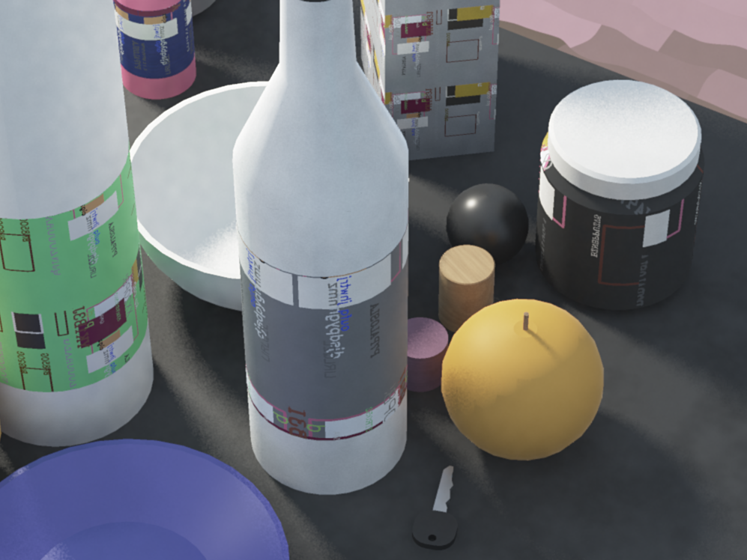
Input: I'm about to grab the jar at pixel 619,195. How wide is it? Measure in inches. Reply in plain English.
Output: I'd say 3.1 inches.
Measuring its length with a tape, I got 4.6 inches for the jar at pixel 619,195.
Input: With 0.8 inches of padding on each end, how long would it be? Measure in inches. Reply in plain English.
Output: That comes to 6.2 inches.
